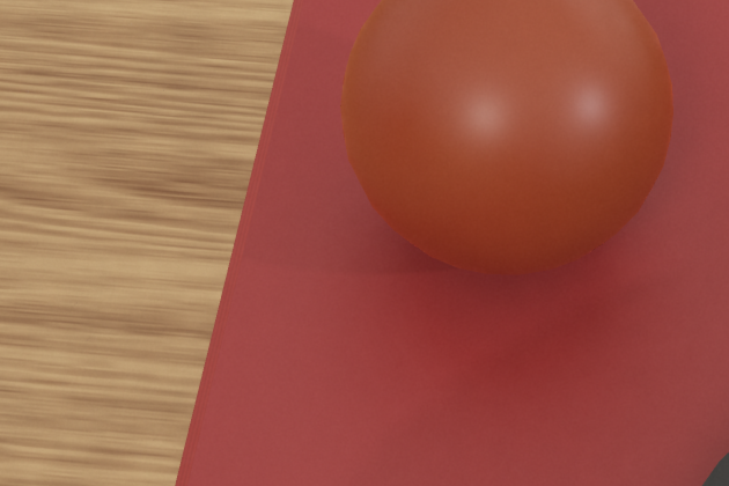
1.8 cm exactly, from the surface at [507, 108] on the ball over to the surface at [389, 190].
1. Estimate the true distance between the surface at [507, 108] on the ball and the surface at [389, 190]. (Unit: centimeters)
You said it's 1.8 cm.
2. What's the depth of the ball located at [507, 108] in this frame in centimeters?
19.2 cm from the camera.
